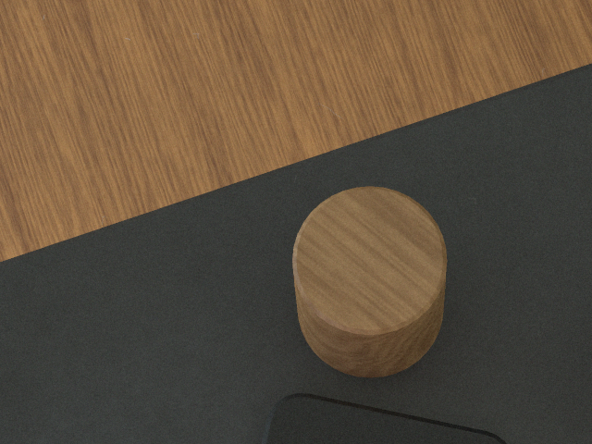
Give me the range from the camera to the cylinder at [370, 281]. Roughly 80.7 cm from the viewpoint.
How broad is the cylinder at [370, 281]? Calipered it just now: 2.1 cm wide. The stated value is 2.1 cm.
